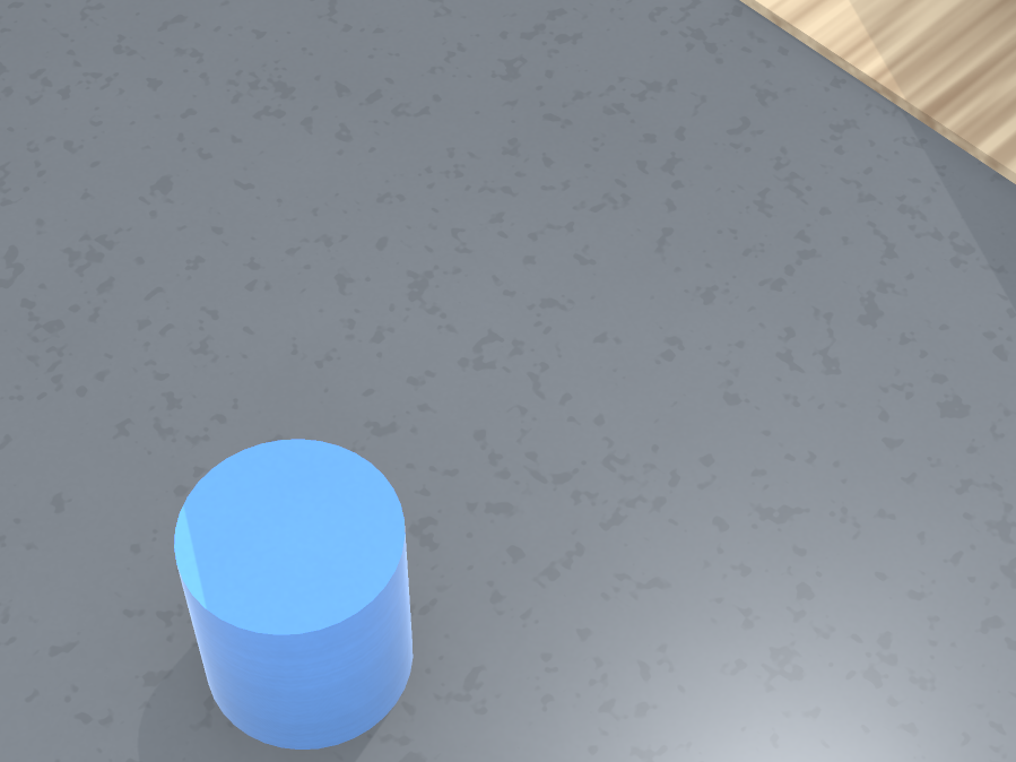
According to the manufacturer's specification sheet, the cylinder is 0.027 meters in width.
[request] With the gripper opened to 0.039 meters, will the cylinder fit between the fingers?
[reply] yes
